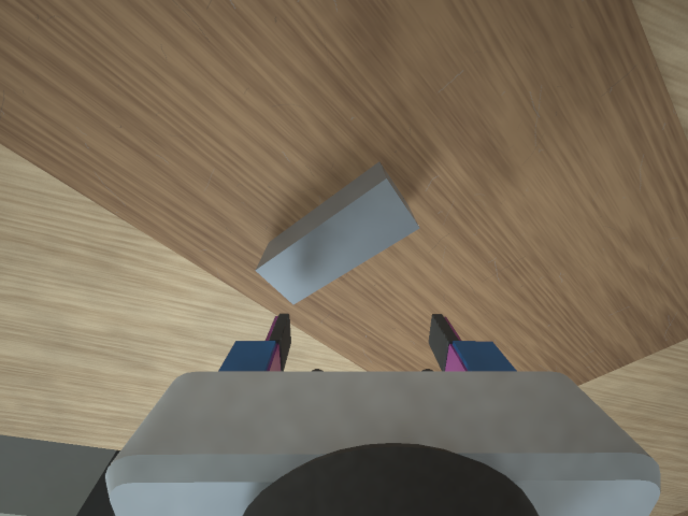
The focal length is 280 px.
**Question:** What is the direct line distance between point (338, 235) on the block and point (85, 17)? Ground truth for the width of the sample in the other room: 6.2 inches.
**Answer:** approx. 5.4 inches

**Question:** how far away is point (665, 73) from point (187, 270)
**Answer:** approx. 10.7 inches

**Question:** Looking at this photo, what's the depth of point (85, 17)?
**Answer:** approx. 4.6 inches

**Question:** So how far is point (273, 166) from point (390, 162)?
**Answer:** approx. 2.4 inches

